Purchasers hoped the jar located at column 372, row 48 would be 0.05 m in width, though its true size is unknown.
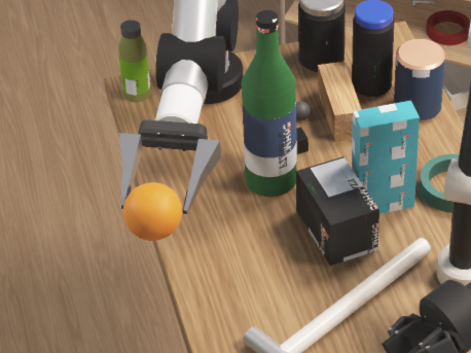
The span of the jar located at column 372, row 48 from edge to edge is 0.06 m.
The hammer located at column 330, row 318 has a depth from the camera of 2.1 m.
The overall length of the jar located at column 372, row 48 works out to 0.15 m.
